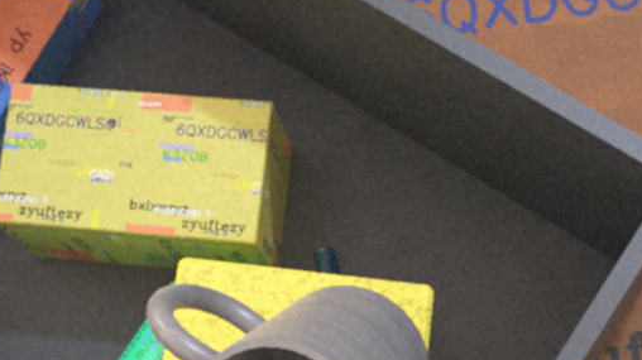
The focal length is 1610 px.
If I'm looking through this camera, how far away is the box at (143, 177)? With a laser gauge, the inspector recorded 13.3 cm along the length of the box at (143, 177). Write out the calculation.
True size: about 13.3 cm (as stated)
Edges: (0, 168), (286, 189)
Size in pixels = sqrt((286 - 0)^2 + (189 - 168)^2) = 287 px
Distance from the camera = focal length * true size / size in pixels = 1610 * 13.3 / 287 = 74.6 cm
